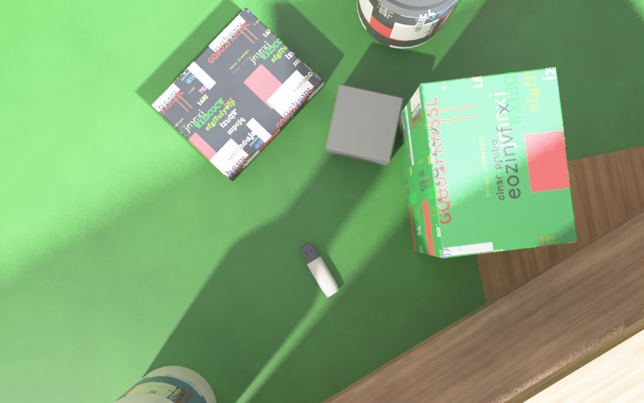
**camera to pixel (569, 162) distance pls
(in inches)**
27.5

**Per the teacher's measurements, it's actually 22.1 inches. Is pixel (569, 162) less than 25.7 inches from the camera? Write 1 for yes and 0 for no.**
1

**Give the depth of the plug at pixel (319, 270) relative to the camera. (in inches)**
21.7

